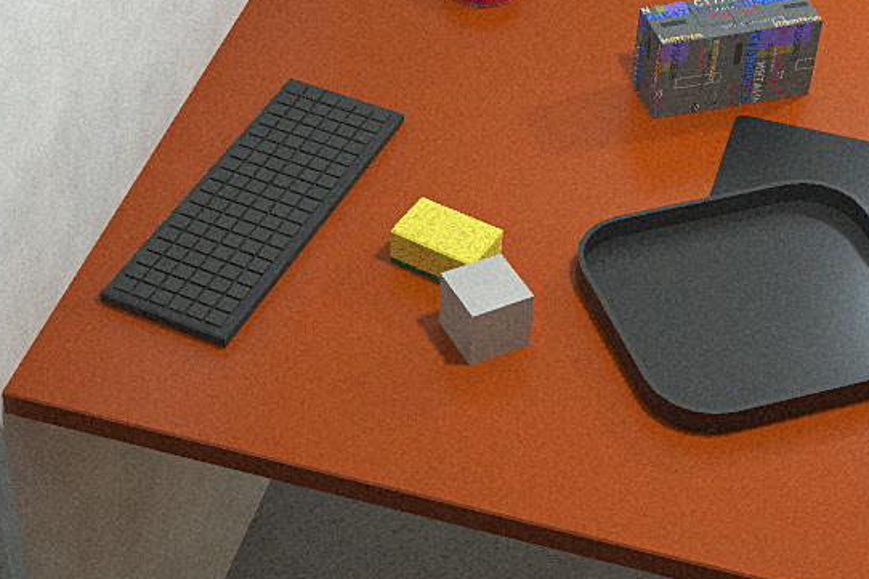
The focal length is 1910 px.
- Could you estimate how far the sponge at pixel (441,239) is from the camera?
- 5.7 ft.
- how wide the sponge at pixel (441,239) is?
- 0.3 ft.
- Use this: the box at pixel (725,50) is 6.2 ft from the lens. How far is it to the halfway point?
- 3.1 ft.
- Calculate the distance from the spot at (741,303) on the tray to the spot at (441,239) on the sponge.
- 0.9 ft.
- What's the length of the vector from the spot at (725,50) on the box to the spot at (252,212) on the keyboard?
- 1.6 ft.
